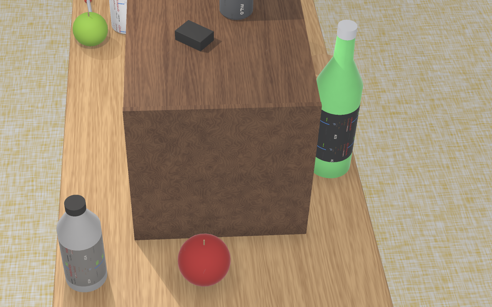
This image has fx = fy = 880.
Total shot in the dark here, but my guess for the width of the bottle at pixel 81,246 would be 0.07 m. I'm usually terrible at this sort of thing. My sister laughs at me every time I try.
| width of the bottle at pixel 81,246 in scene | 0.06 m |
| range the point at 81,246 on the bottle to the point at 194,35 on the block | 0.35 m |
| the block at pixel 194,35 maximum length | 0.05 m |
